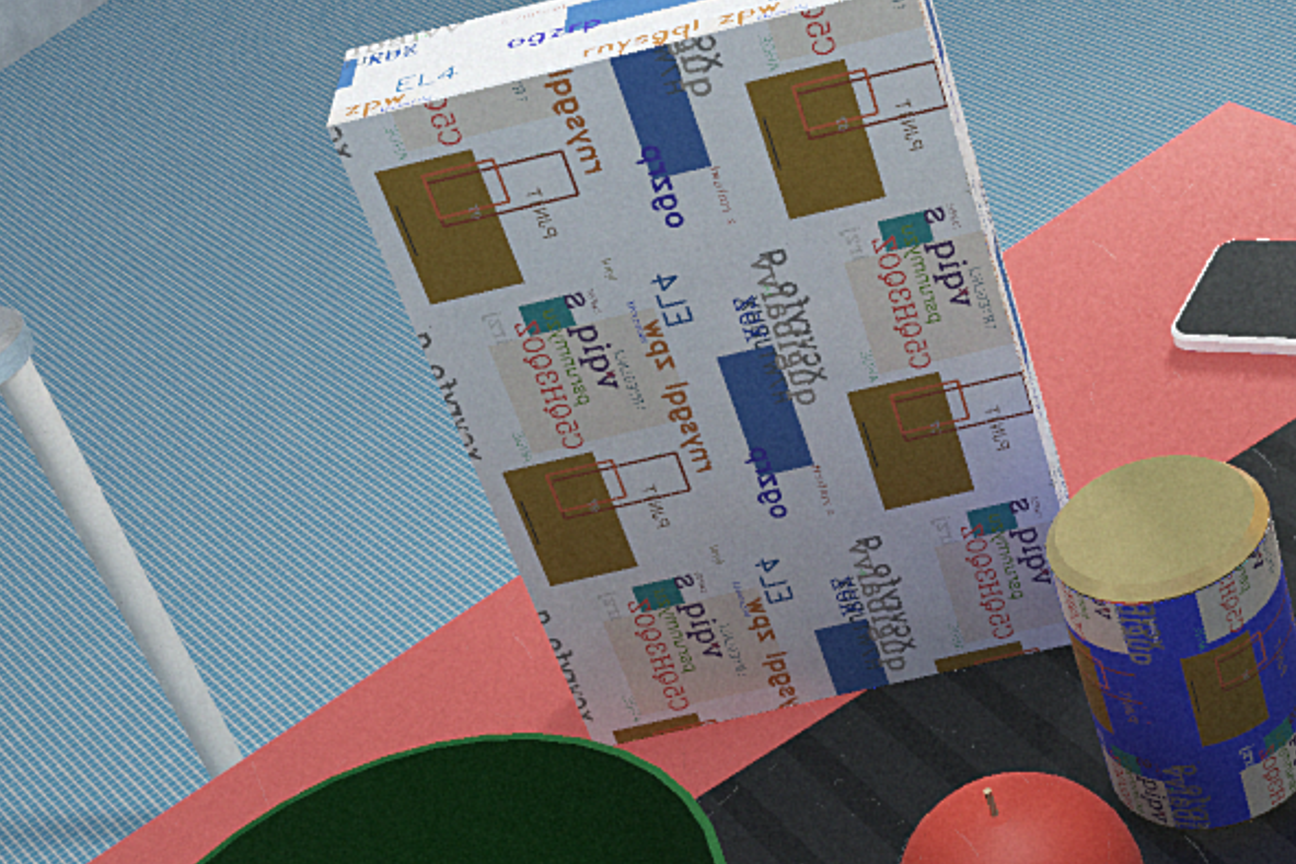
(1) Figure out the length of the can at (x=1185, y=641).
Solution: 0.126 m.
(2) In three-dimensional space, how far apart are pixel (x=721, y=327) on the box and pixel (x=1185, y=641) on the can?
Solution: 0.194 m.
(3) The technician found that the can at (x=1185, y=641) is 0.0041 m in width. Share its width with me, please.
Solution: I think there's been a mix-up: it looks like 0.071 m, not 0.0041 m.
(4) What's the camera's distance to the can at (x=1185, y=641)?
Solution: 0.908 m.
